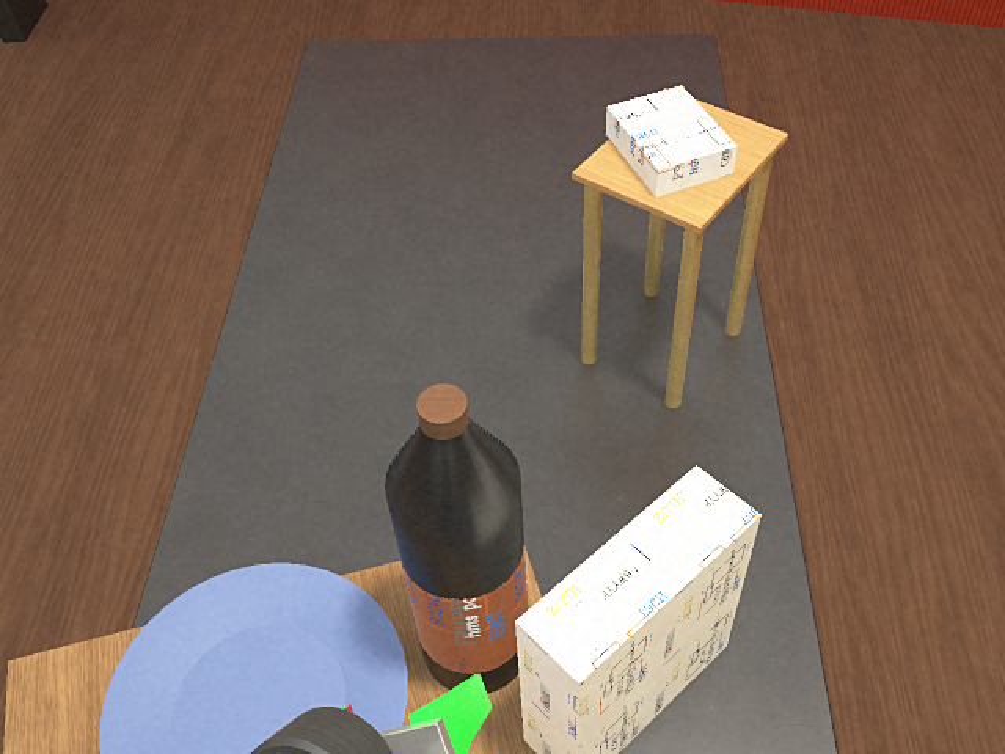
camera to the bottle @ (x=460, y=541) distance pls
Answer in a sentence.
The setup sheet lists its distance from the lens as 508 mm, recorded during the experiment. Relative to the camera, the bottle @ (x=460, y=541) sits at a depth of 508 mm.
